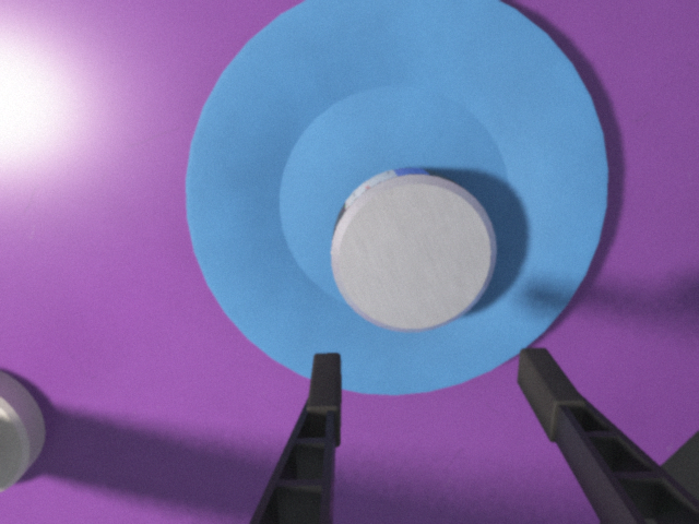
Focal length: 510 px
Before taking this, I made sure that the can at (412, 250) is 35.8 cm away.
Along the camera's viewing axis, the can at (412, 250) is 35.8 cm out.
